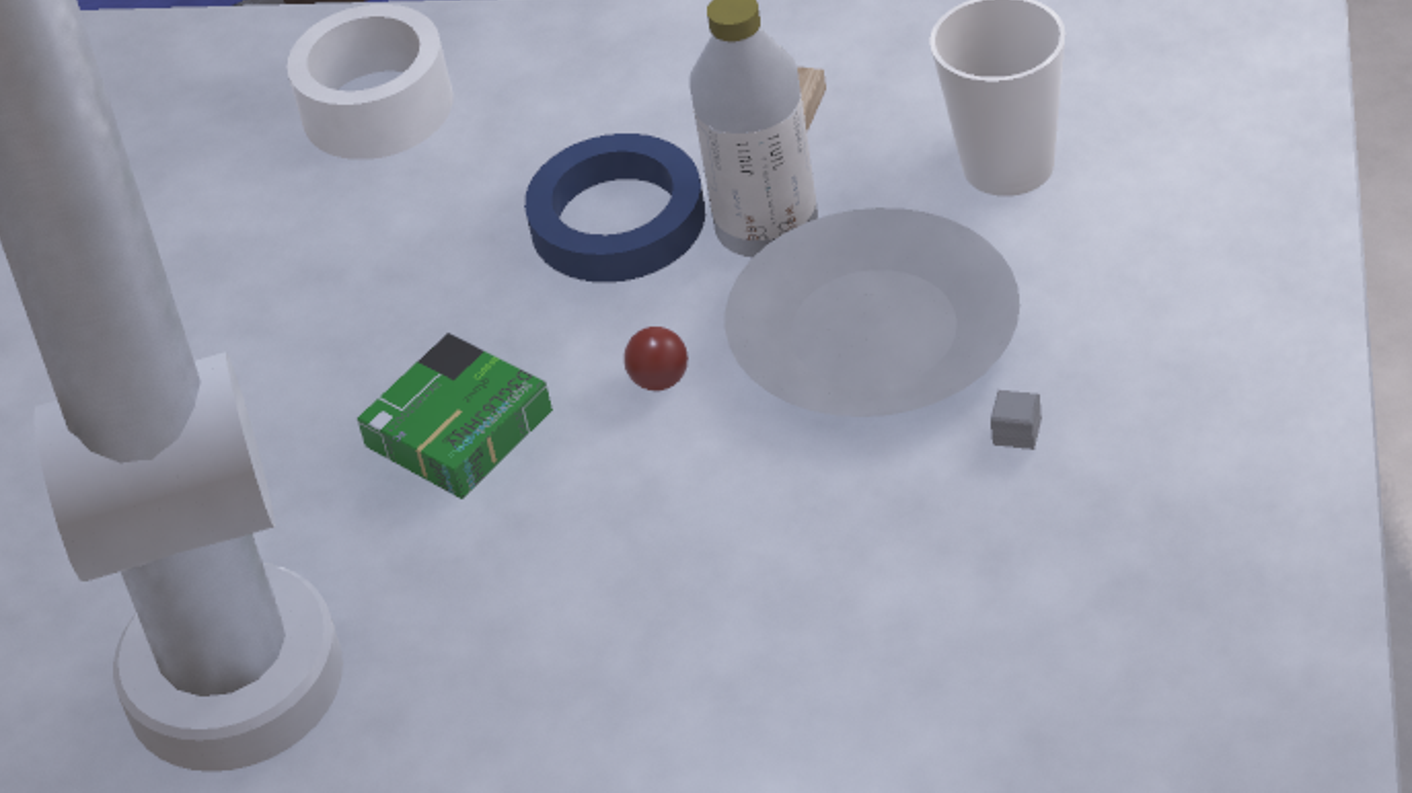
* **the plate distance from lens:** 1.71 meters
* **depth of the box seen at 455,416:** 1.67 meters
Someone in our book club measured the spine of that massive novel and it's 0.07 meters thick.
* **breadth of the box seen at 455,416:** 0.09 meters
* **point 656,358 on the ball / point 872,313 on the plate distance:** 0.14 meters
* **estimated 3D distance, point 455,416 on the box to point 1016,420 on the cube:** 0.32 meters
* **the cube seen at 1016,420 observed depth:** 1.6 meters
